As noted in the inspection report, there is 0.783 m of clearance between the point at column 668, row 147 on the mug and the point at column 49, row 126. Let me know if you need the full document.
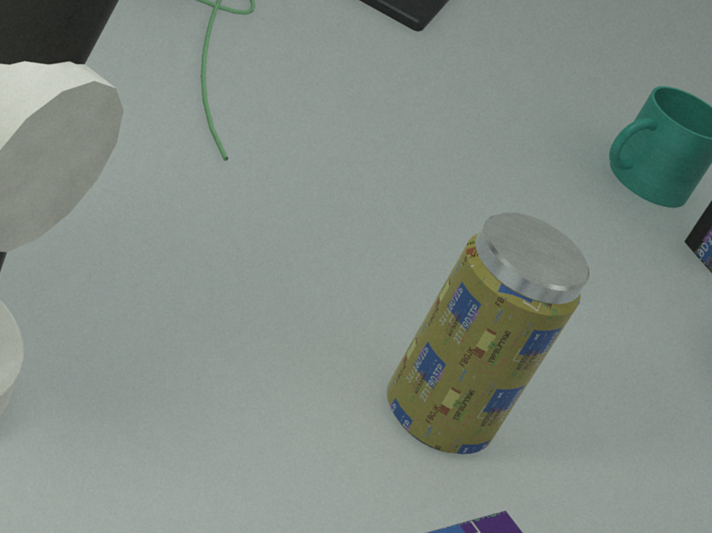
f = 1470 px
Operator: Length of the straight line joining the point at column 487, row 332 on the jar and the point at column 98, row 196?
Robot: It comes to 0.311 m.
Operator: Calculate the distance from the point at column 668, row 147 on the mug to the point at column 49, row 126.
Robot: You said it's 0.783 m.
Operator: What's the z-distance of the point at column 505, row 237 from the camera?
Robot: Depth: 0.92 m.
